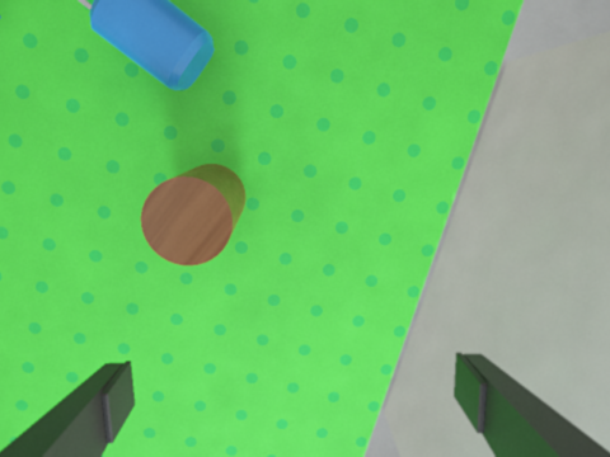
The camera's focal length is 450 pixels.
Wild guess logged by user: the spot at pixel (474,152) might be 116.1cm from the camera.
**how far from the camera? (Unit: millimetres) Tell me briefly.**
Depth: 839 mm.

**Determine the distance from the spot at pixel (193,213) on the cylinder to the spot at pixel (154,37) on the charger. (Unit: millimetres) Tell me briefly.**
About 63 mm apart.

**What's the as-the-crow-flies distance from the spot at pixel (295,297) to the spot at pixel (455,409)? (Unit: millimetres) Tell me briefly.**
About 574 mm, straight-line.

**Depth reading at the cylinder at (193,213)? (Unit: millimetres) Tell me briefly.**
It's 140 mm away.

